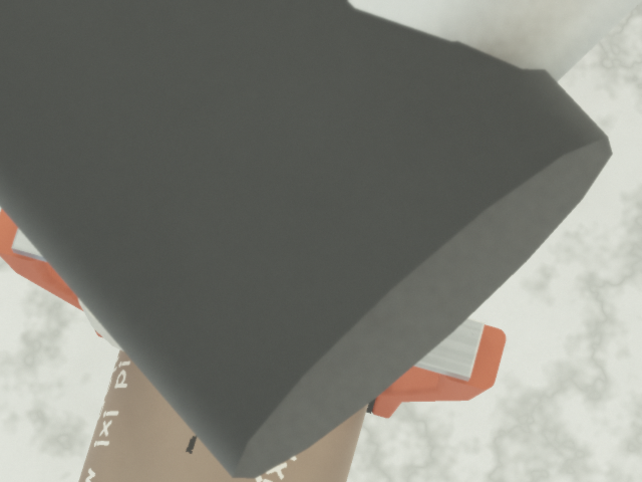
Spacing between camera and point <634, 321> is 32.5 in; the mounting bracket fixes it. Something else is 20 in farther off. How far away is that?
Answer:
It works out to 52.5 in.
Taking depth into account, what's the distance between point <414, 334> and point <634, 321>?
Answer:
16.1 in
